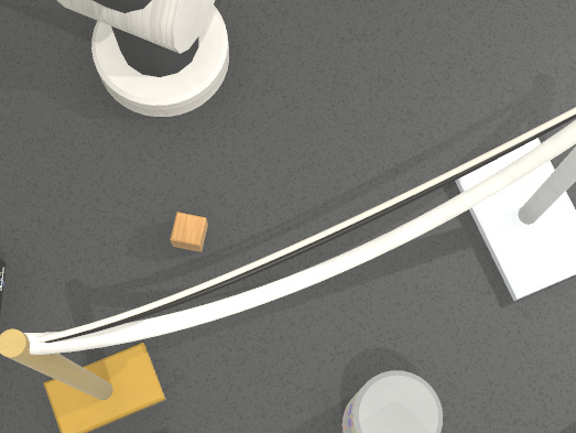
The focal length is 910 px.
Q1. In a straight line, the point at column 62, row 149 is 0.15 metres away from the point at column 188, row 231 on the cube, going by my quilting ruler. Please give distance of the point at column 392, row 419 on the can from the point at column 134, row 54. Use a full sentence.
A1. The direct distance between the point at column 392, row 419 on the can and the point at column 134, row 54 works out to 0.376 metres.

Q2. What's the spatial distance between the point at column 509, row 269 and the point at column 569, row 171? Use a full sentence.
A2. The direct distance between the point at column 509, row 269 and the point at column 569, row 171 works out to 0.146 metres.

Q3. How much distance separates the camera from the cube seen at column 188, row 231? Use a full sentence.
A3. The cube seen at column 188, row 231 is at a depth of 0.794 metres.

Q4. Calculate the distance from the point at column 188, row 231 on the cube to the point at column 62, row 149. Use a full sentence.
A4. Taking depth into account, the point at column 188, row 231 on the cube and the point at column 62, row 149 are 0.15 metres apart.

